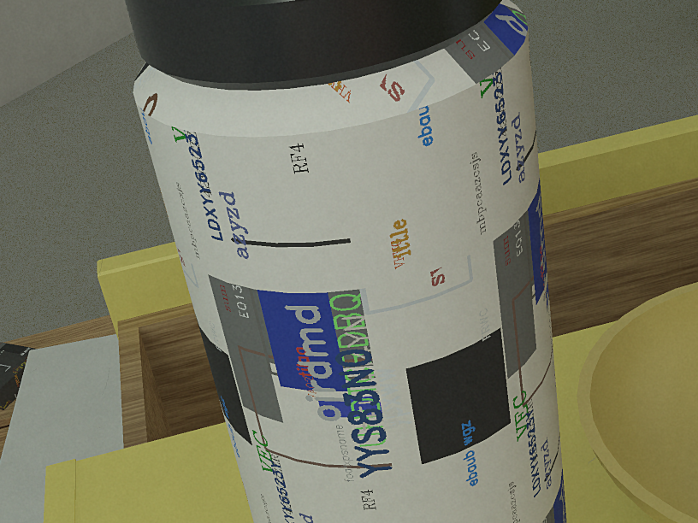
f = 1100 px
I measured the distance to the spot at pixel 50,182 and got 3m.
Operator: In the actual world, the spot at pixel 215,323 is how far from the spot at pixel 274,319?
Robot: 0.015m.
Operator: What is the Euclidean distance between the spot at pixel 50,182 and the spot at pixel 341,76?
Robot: 2.97m.
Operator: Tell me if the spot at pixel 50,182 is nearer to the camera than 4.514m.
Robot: Yep.
